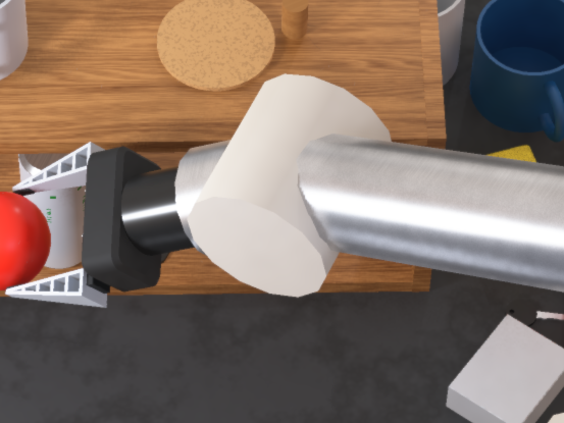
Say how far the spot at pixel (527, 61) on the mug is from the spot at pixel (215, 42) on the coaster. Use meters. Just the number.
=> 0.36
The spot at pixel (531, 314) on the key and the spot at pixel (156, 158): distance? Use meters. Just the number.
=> 0.33
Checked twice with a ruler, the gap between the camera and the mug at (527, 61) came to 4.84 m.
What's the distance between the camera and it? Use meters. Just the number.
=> 4.84
